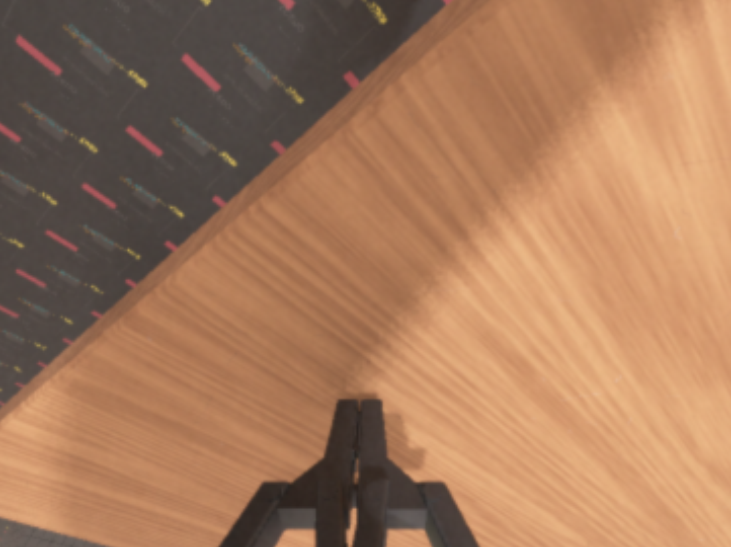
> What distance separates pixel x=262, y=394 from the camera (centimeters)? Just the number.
14.1
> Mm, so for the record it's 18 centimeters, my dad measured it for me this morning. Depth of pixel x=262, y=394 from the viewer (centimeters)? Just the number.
18
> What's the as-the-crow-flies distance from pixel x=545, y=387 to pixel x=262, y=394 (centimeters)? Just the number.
12.3
